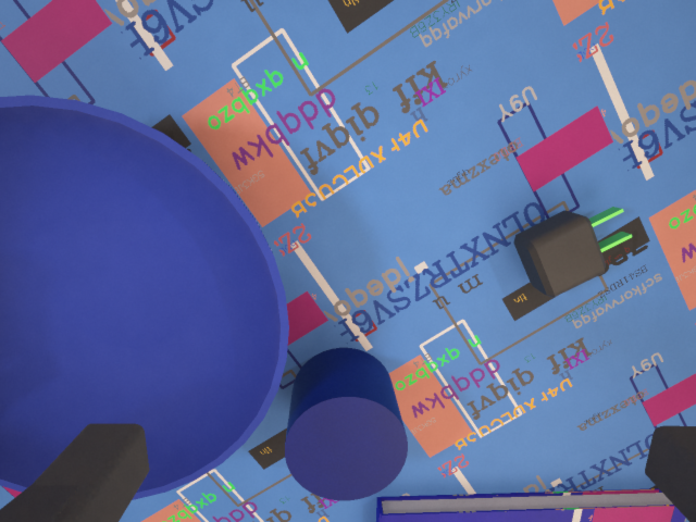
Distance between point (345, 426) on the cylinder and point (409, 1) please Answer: 17.1 centimeters.
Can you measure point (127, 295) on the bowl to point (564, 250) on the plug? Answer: 19.2 centimeters.
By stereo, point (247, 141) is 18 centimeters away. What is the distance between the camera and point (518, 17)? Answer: 17.2 centimeters.
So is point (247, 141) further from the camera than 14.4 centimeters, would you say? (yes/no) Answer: Yes.
